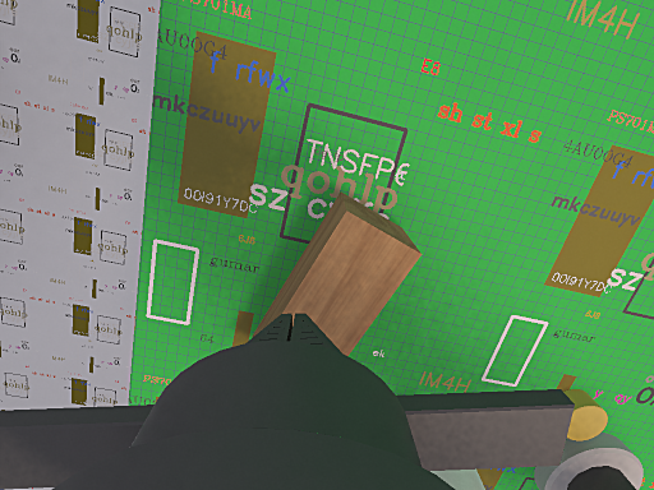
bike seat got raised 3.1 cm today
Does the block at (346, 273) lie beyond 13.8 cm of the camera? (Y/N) Y
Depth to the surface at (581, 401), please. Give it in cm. 30.6
